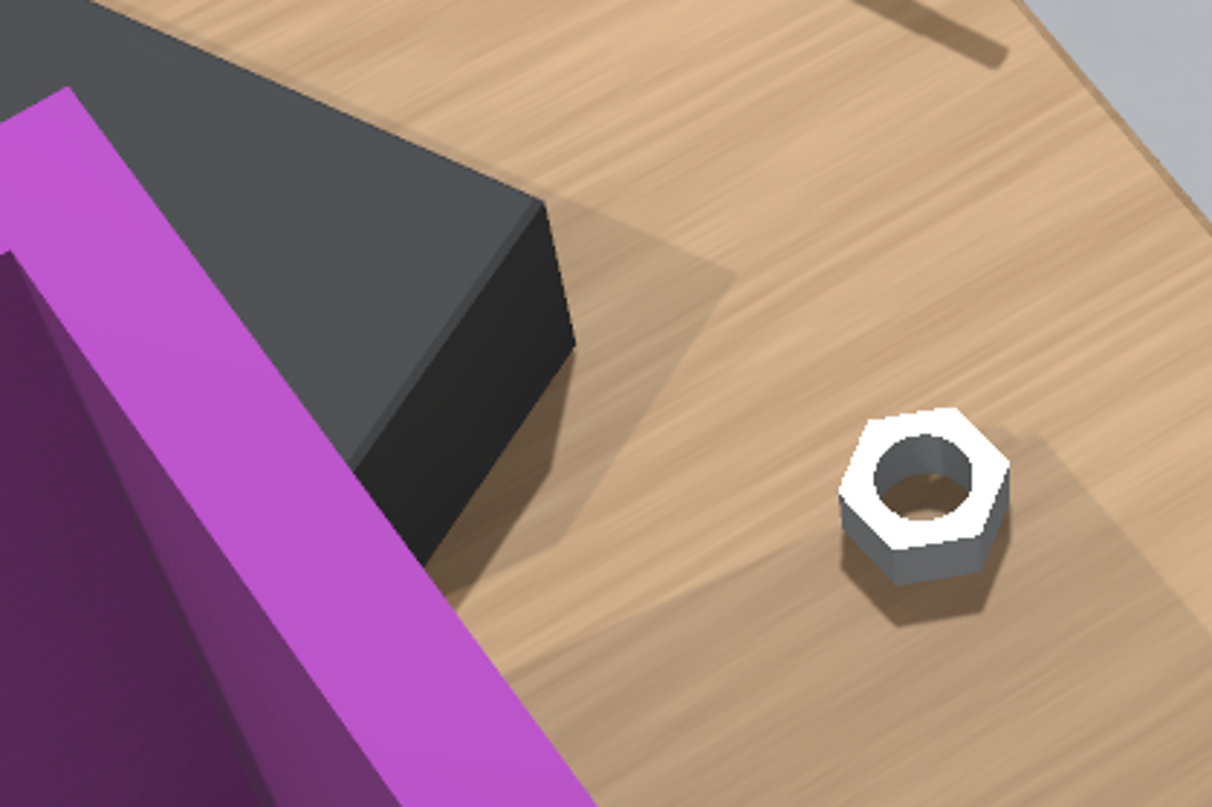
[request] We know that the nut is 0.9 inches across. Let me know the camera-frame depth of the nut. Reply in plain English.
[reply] That's 20 inches.
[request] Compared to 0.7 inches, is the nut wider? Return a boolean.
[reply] True
